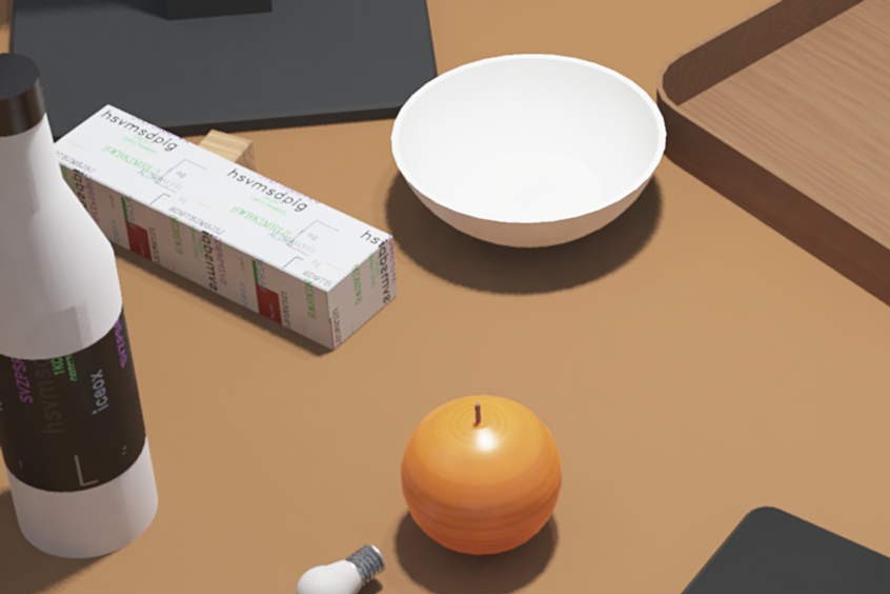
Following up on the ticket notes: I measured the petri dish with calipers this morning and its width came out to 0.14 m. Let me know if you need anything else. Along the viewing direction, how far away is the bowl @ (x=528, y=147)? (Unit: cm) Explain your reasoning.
Physical span ≈ 13.0 cm
Edge pixels: (392, 151), (662, 151)
Apparent span = 662 - 392 = 270 px
Focal length ≈ 2570 px
Distance = focal length × physical span / apparent span = 2570 × 13.0 / 270 = 123.7 cm
